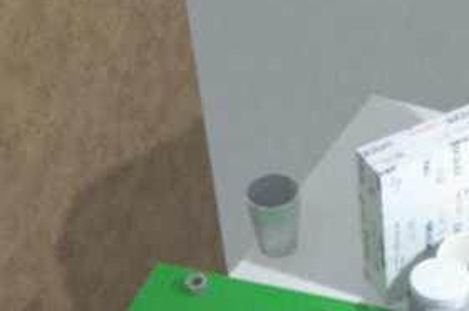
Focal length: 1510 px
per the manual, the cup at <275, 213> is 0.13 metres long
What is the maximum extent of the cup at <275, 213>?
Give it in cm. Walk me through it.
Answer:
Actual span: about 13.0 cm, as given
There's nothing to calculate: the length is 13.0 cm.
